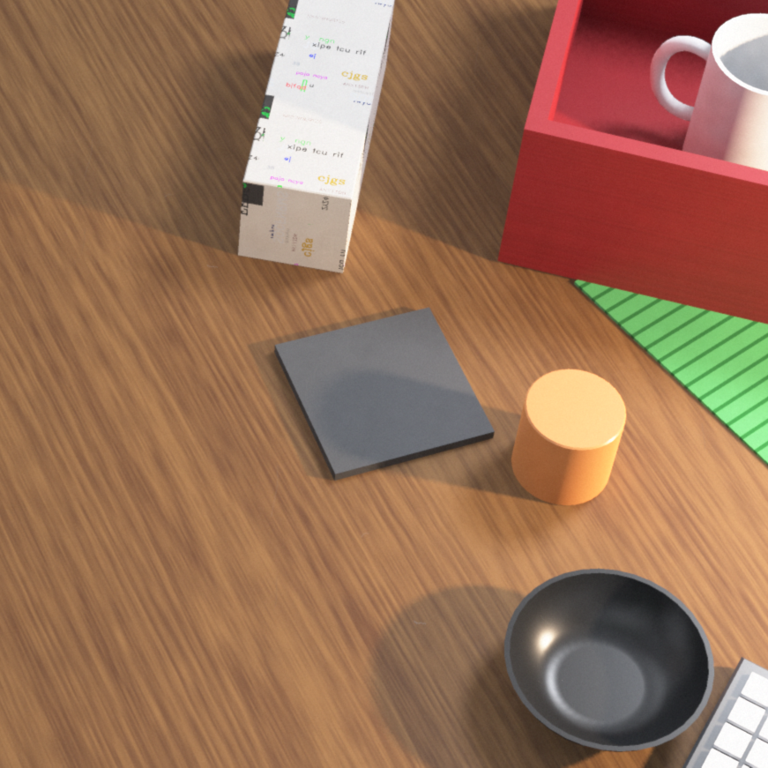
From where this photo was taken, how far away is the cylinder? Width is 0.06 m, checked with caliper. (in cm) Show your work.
Actual size = 6.0 cm, as given
Opposite edges: (519, 425), (616, 449)
Apparent size = sqrt((616 - 519)^2 + (449 - 425)^2) = 100 px
Focal length ≈ 2230 px
Depth = focal length * actual size / apparent size = 2230 * 6.0 / 100 = 133.8 cm
